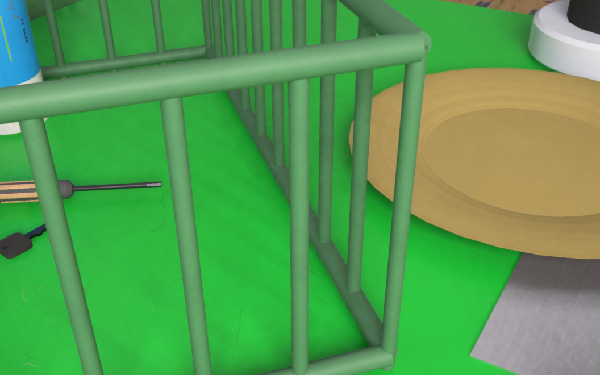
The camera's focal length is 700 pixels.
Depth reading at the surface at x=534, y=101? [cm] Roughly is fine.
58
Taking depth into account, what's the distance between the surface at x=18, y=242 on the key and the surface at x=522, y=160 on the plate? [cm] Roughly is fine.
35
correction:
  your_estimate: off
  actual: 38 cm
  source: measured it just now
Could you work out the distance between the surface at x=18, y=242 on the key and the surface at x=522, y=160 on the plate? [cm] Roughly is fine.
38
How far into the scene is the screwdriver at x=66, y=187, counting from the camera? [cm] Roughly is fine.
51
